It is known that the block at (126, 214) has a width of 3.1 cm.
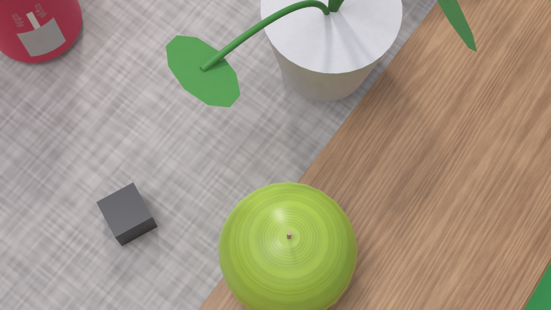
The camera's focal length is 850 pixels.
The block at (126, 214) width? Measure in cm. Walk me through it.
Real span = 3.1 cm (from the question)
There's nothing to calculate: the width is 3.1 cm.
